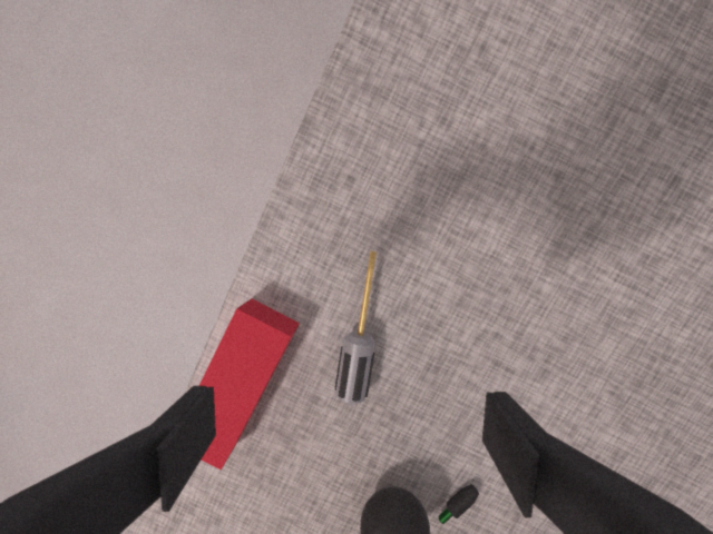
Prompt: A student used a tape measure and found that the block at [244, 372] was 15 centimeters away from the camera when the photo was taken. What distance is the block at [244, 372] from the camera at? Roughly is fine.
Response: 15 centimeters.

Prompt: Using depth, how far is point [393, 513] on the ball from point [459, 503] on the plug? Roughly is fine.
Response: Straight line: 4 centimeters.

